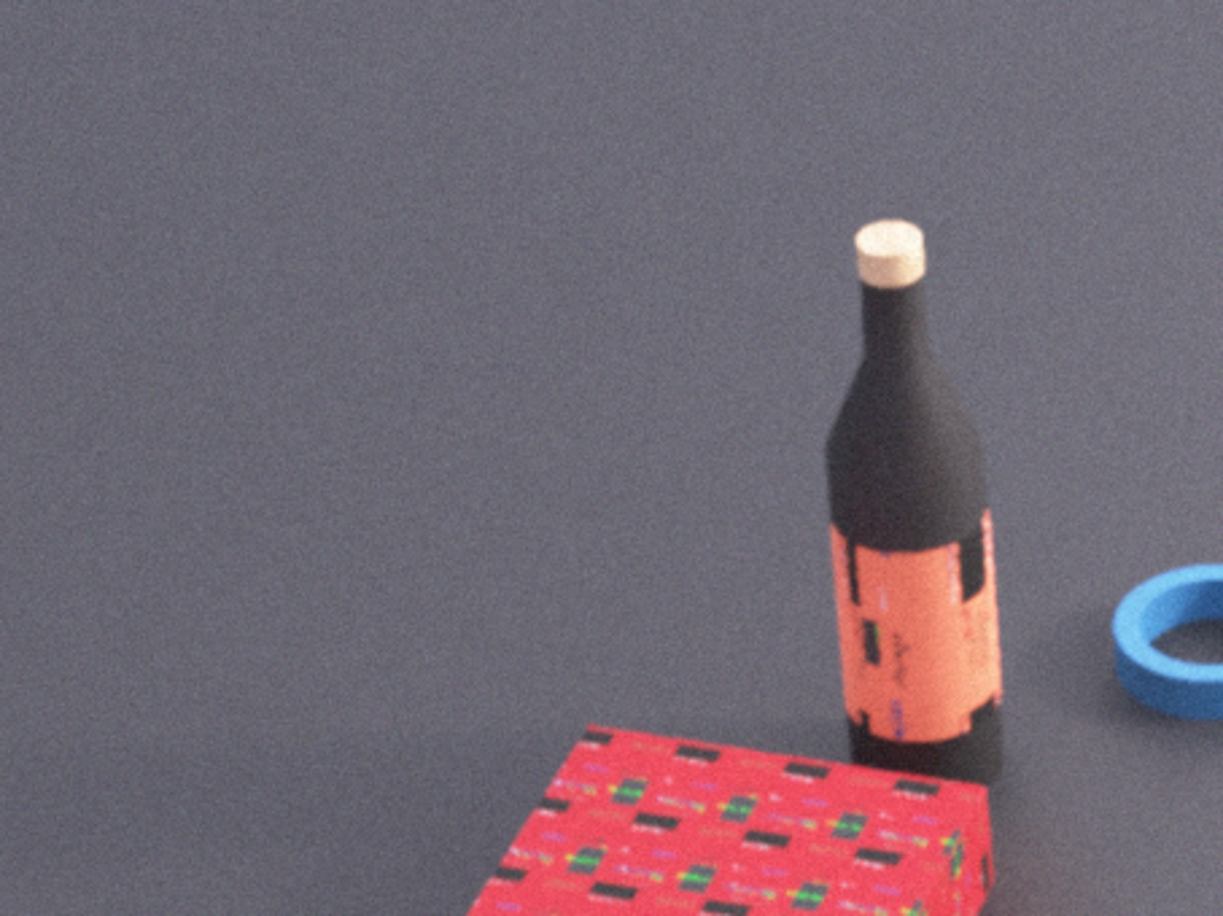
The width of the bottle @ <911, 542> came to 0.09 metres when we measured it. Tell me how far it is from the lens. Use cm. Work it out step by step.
Physical size = 9.0 cm (from the question)
Edge pixels: (831, 510), (987, 500)
Size in pixels = √((987 - 831)² + (510 - 500)²) = 156 px
Focal length ≈ 5660 px
Distance = focal length · physical size / size in pixels = 5660 · 9.0 / 156 = 326.5 cm
